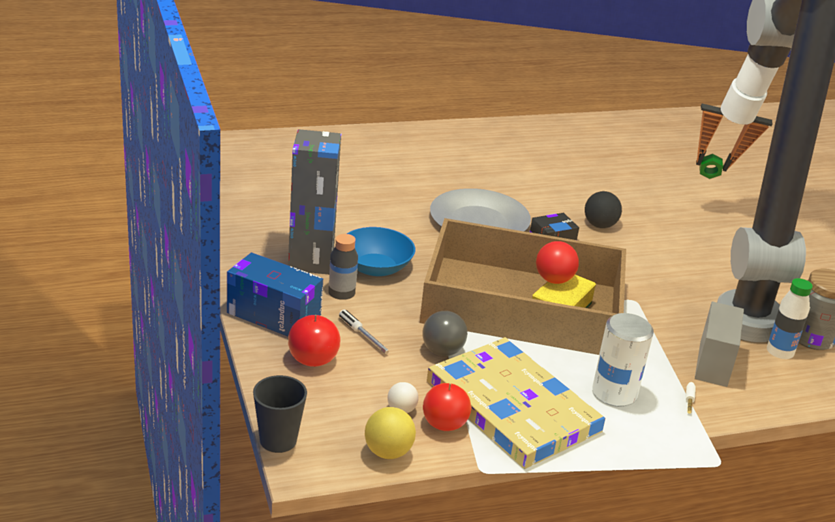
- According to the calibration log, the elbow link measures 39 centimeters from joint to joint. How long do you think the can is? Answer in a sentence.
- The overall length of the can works out to 13 centimeters.
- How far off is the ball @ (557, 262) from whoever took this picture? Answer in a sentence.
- The range from the camera to the ball @ (557, 262) is 177 centimeters.
